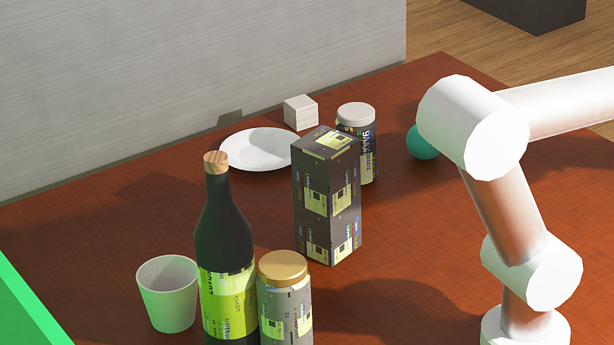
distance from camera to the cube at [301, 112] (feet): 6.7
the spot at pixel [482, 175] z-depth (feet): 4.2
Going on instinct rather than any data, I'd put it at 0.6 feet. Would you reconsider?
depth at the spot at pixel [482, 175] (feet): 4.2
